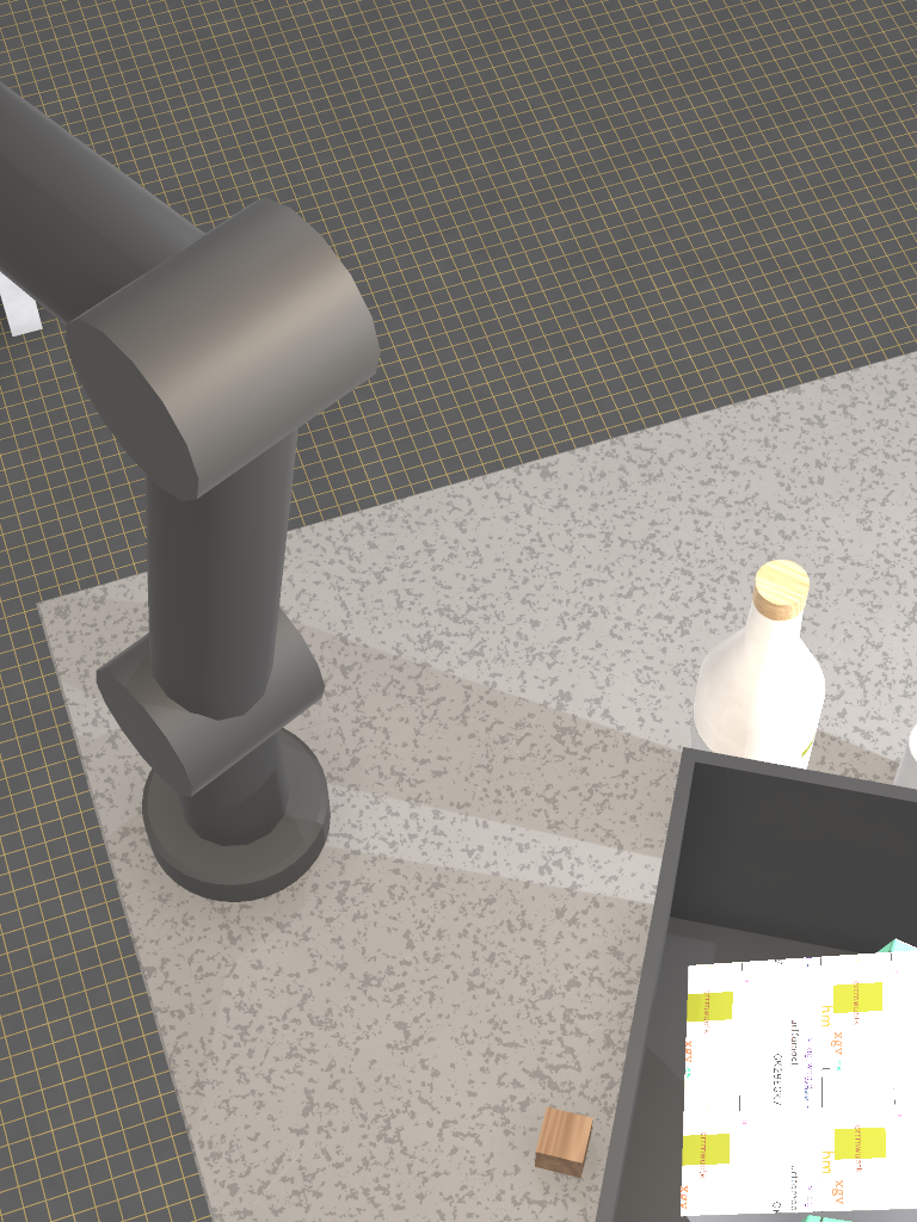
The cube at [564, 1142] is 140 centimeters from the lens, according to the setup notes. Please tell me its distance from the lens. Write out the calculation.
Distance from the camera = 140.0 cm (your figure)
No estimate is needed, so the answer is 140.0 cm.
